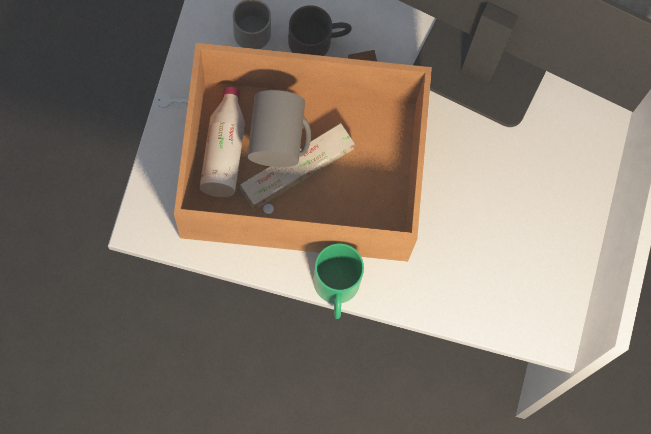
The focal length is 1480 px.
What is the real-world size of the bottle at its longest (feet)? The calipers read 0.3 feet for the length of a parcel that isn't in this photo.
0.7
